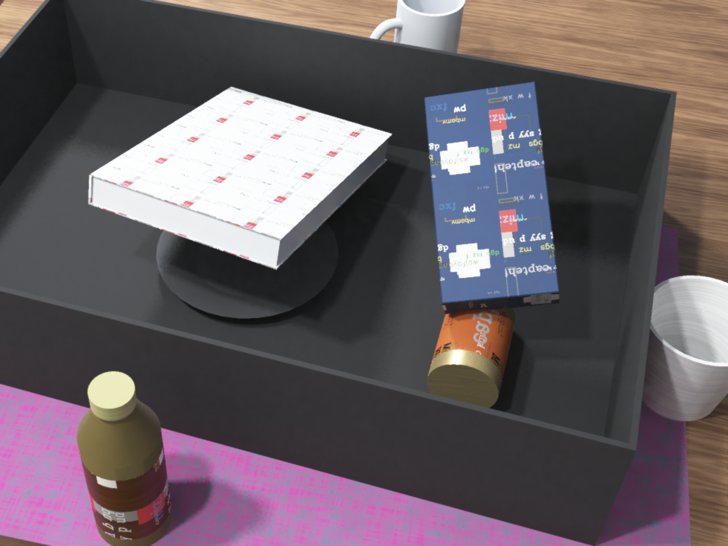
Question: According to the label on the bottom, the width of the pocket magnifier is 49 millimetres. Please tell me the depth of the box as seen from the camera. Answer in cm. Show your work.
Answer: True span ≈ 8.8 cm
Edges: (433, 203), (547, 192)
Span in the image = √((547 − 433)² + (203 − 192)²) = 115 px
Focal length ≈ 1070 px
Depth = focal length × true span ÷ span in the image = 1070 × 8.8 ÷ 115 = 81.9 cm
